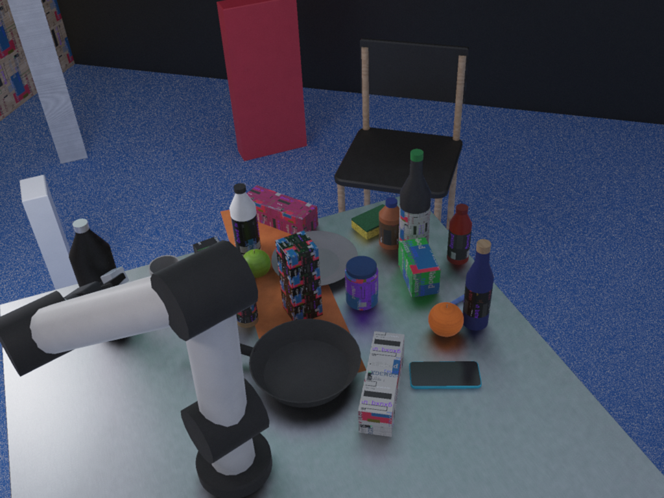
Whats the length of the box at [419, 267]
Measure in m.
0.14
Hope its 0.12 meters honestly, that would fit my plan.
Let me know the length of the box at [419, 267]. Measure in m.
0.14
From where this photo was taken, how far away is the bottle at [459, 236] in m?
1.78
